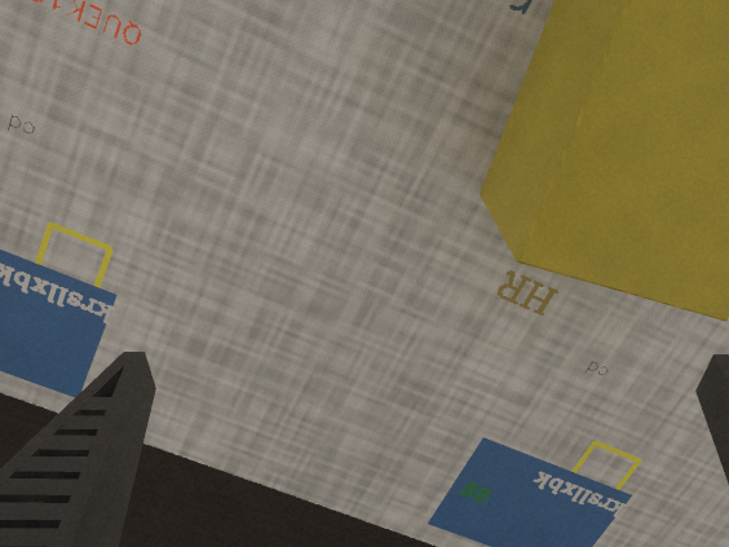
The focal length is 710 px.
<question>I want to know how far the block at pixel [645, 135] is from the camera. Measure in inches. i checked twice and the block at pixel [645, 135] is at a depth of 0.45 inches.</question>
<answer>I think there's been a mix-up: it looks like 6.5 inches, not 0.45 inches.</answer>
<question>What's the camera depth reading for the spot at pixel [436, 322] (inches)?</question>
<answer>~9.8 inches</answer>
